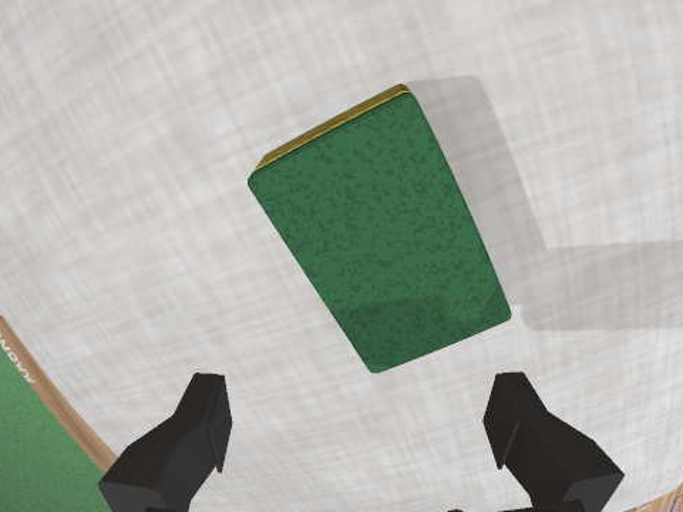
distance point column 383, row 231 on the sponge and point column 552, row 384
Around 0.13 m, point to point.
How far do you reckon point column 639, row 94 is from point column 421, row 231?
I'd say 0.1 m.
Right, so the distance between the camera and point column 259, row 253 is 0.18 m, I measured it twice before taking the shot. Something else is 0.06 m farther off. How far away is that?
That comes to 0.24 m.
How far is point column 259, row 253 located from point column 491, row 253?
0.09 m
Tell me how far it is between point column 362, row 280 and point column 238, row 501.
I get 0.195 m.
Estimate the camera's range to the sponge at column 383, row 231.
0.144 m.
